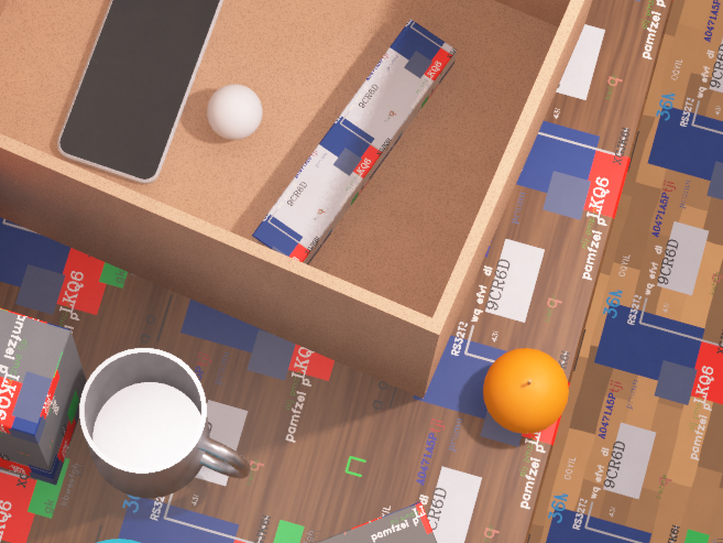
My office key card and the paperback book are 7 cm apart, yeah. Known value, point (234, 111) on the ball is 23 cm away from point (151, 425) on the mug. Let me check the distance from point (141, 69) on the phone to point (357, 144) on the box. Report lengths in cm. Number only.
17
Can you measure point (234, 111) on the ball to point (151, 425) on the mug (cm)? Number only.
23
